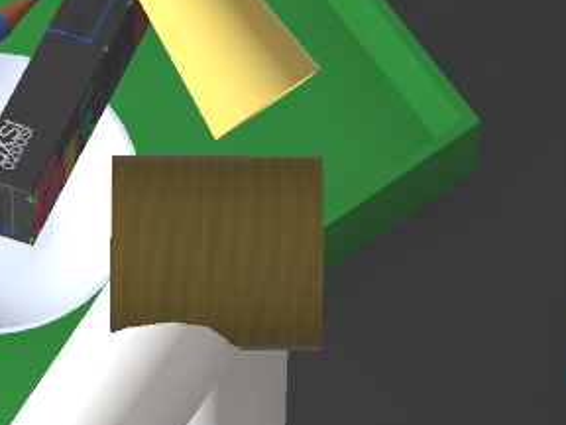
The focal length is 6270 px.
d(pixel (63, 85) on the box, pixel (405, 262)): 0.2 meters.
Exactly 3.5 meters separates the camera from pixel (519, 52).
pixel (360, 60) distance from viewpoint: 3.5 meters.
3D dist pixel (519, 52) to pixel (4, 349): 0.3 meters.
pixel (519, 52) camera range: 3.5 meters.
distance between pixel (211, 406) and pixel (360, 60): 0.5 meters.
